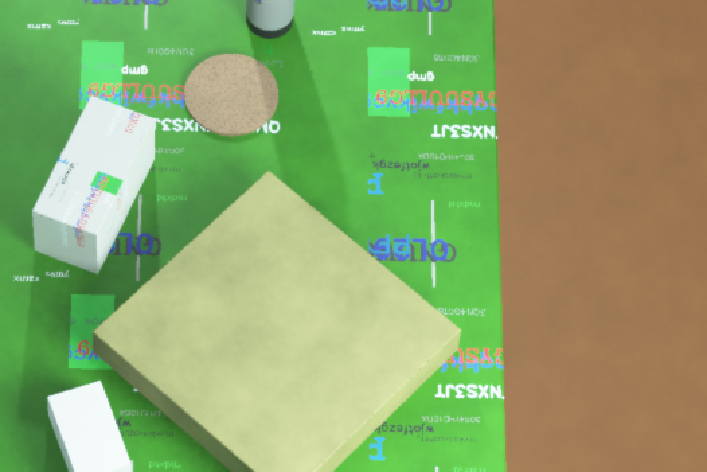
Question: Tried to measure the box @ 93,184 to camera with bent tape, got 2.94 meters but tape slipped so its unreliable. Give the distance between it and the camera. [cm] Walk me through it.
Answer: Actual size ≈ 15.2 cm
Endpoints: (56, 258), (130, 110)
Apparent size = sqrt((130 - 56)^2 + (258 - 110)^2) = 165 px
Focal length ≈ 3560 px
Distance from the camera = focal length * actual size / apparent size = 3560 * 15.2 / 165 = 328.0 cm
